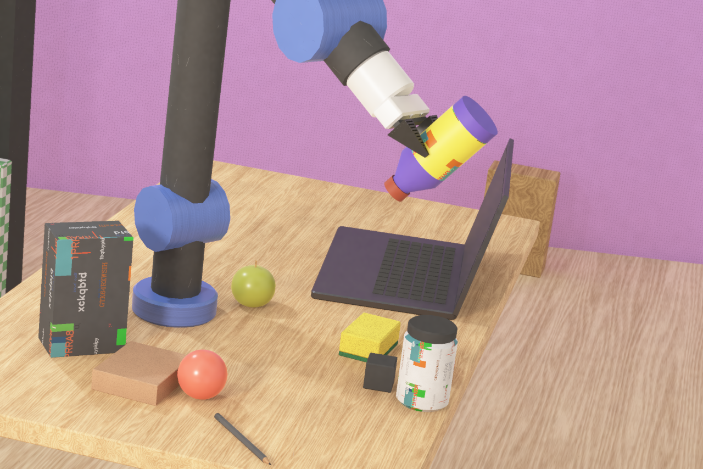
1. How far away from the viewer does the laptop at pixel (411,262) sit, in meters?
2.53
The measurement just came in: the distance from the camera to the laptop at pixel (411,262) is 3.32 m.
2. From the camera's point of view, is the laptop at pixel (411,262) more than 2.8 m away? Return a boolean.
true
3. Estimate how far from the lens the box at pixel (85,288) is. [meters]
2.68
